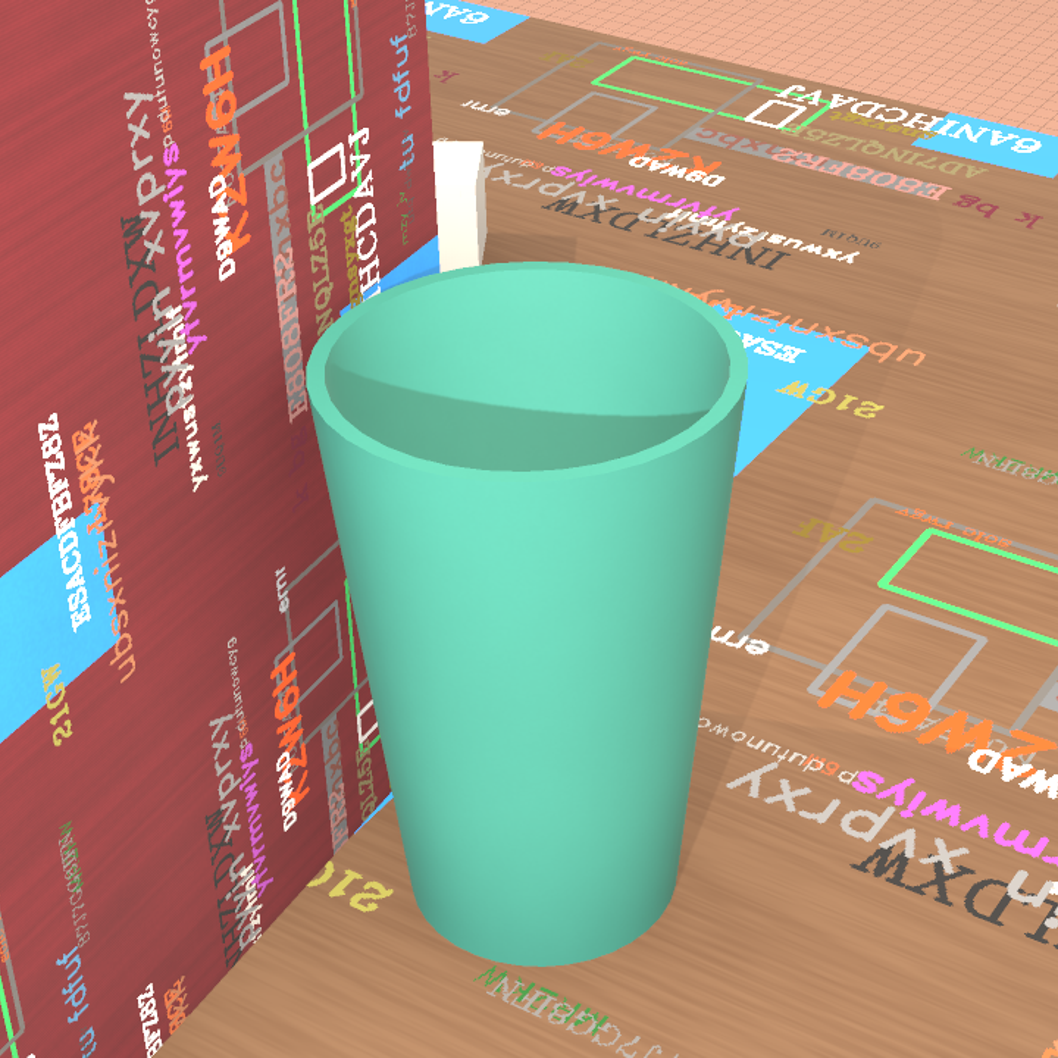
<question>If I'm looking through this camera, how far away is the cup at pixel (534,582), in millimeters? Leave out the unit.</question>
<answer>356</answer>
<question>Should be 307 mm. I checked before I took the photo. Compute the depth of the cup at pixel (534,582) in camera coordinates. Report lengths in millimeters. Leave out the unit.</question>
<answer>307</answer>
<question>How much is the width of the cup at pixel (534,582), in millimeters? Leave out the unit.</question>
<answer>54</answer>
